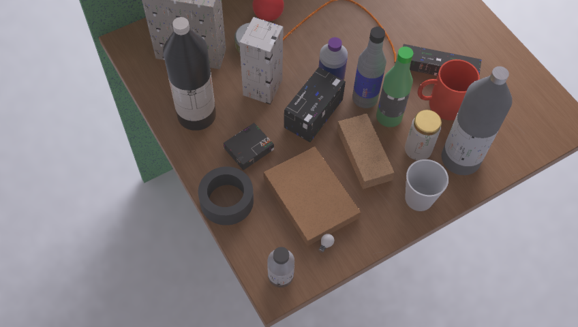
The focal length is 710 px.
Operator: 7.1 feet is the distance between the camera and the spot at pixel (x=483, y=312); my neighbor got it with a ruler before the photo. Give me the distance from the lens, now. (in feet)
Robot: 7.1 feet.
